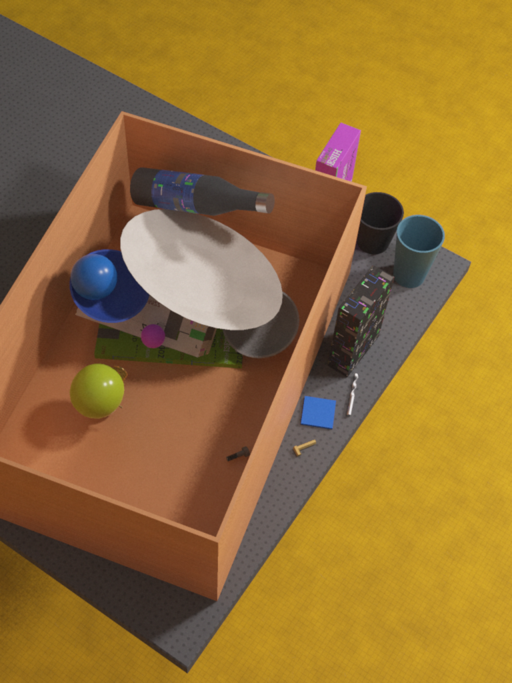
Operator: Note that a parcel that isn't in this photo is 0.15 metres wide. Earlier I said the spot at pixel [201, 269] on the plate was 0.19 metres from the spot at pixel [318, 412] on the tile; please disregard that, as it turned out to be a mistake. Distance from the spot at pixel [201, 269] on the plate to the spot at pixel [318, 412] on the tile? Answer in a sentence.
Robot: The direct distance between the spot at pixel [318, 412] on the tile and the spot at pixel [201, 269] on the plate works out to 0.28 metres.
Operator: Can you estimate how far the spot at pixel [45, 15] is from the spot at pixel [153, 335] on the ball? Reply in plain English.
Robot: Straight-line distance, the spot at pixel [153, 335] on the ball to the spot at pixel [45, 15]: 1.92 metres.
